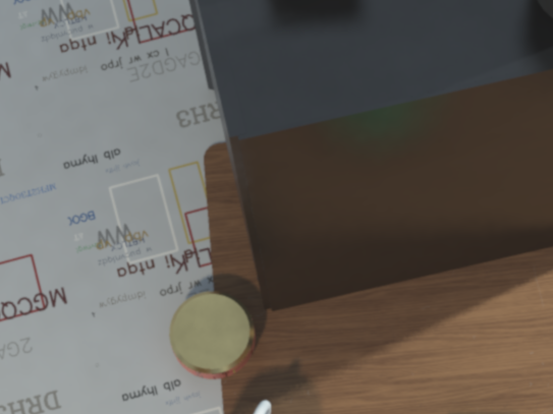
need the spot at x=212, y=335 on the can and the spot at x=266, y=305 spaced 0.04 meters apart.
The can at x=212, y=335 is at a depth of 2.09 meters.
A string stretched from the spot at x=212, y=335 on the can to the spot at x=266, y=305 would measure 0.07 meters.
